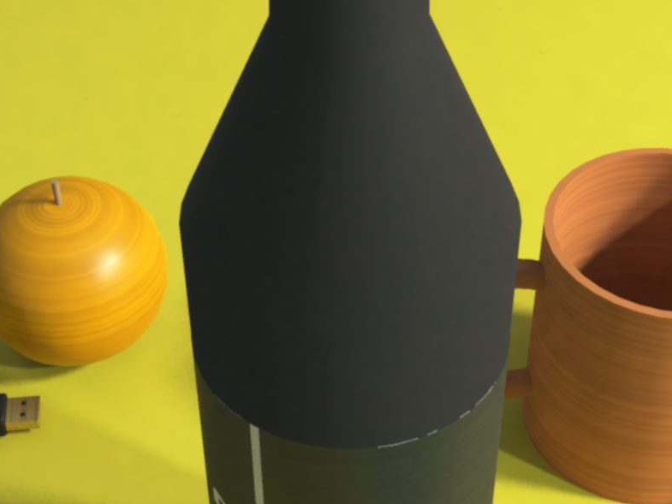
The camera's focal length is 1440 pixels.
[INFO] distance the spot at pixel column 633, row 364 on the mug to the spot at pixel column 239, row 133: 20 centimetres
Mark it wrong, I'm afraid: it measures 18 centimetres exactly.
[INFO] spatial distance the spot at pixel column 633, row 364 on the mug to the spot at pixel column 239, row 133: 18 centimetres
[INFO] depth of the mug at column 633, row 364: 40 centimetres
